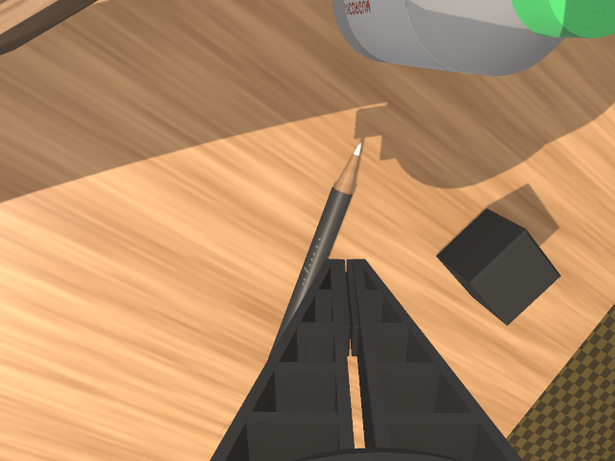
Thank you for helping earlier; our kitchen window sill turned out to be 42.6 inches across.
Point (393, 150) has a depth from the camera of 9.6 inches.
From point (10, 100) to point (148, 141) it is 2 inches.
